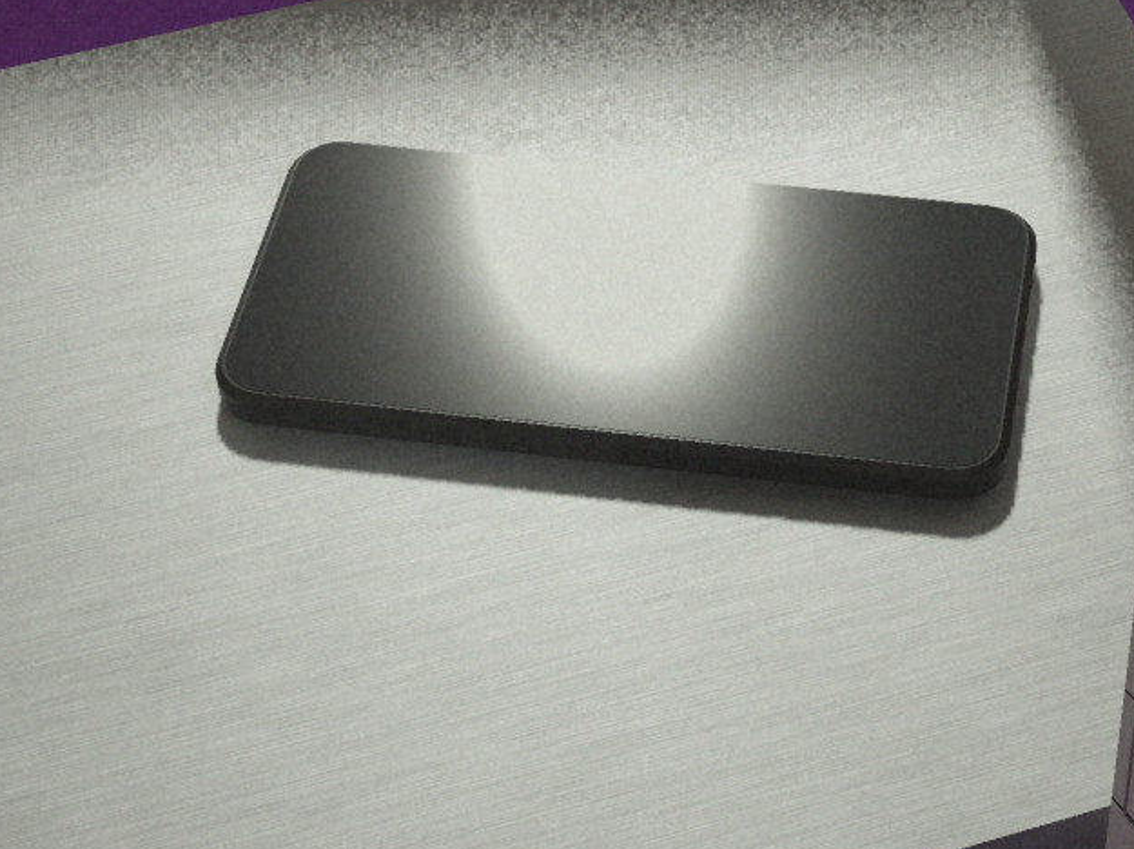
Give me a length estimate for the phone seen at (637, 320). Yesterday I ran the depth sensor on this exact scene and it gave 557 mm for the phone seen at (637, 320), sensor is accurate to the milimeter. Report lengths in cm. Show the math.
Depth ≈ 55.7 cm (as stated)
Edge pixels: (251, 273), (1021, 358)
Apparent size = √((1021 - 251)² + (358 - 273)²) = 775 px
Focal length ≈ 3110 px
True size = depth × apparent size / focal length = 55.7 × 775 / 3110 = 13.9 cm
